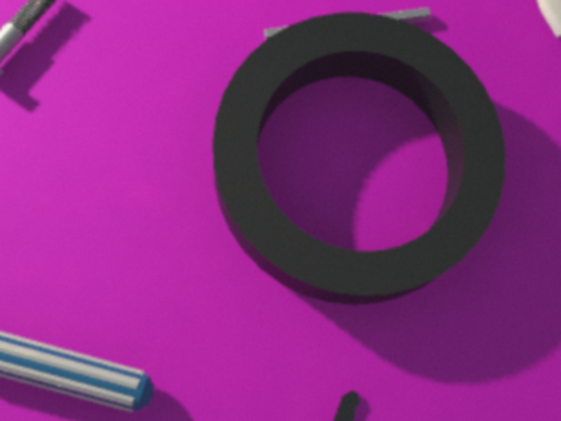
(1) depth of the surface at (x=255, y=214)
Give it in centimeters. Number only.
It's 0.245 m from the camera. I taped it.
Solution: 24.5
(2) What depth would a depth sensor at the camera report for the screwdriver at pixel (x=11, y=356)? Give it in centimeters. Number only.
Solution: 23.9
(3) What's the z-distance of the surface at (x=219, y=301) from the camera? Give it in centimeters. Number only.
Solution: 25.8
